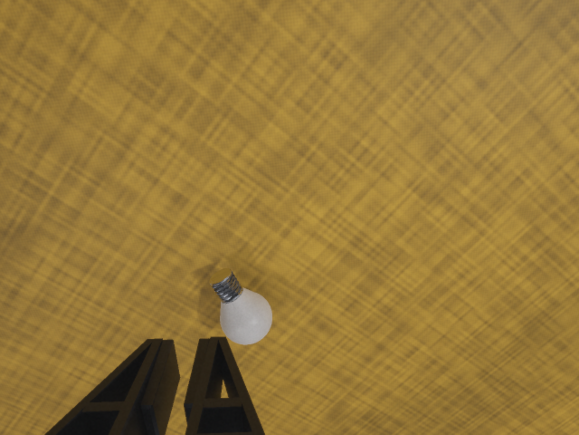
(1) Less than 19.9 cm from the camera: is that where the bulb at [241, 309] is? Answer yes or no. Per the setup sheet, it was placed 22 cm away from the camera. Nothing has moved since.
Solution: No.
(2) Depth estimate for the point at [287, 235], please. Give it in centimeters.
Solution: 23 cm.
